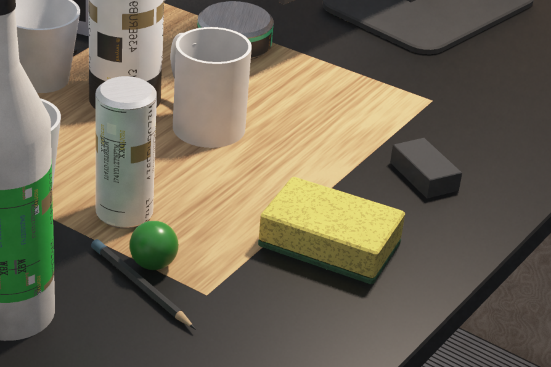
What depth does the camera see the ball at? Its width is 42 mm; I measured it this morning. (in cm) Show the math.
Real size = 4.2 cm (from the question)
Opposite edges: (129, 245), (178, 245)
Apparent size = 178 - 129 = 49 px
Focal length: about 1310 px
Depth = focal length * real size / apparent size = 1310 * 4.2 / 49 = 112.3 cm
